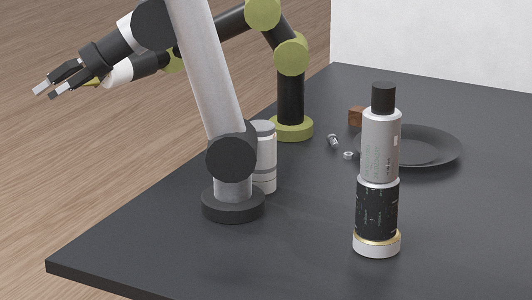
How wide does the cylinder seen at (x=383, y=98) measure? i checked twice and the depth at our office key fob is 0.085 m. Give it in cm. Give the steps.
Depth ≈ 153.5 cm
Edges: (371, 97), (395, 98)
Size in the image = √((395 - 371)² + (98 - 97)²) = 24 px
Focal length ≈ 930 px
Real size = depth · size in the image / focal length = 153.5 · 24 / 930 = 4.0 cm
